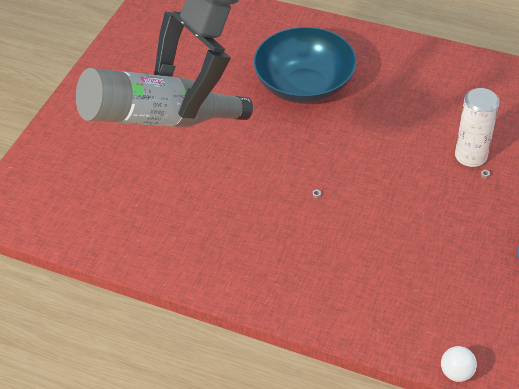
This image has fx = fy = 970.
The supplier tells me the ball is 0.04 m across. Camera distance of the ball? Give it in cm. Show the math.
Actual span ≈ 4.0 cm (given)
Endpoints: (441, 363), (476, 363)
Span in the image = 476 - 441 = 35 px
Depth = focal length * actual span / span in the image = 970 * 4.0 / 35 = 110.9 cm
